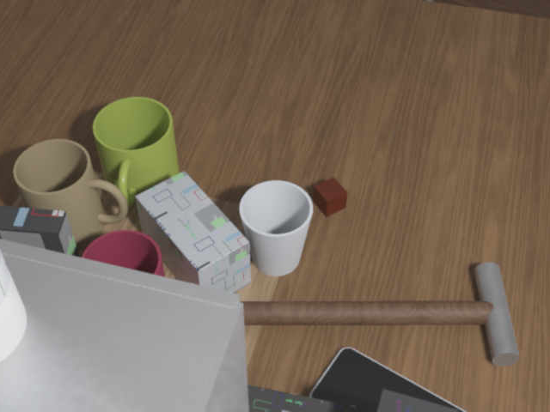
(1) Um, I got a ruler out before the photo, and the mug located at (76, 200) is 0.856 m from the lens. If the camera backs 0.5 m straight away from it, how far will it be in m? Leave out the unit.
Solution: 1.356
